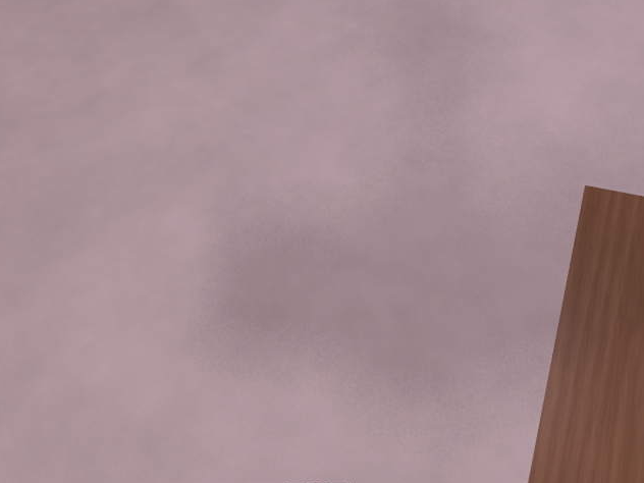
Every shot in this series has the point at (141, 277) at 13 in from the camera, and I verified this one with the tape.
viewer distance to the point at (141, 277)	13 in.
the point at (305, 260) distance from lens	12.9 in.
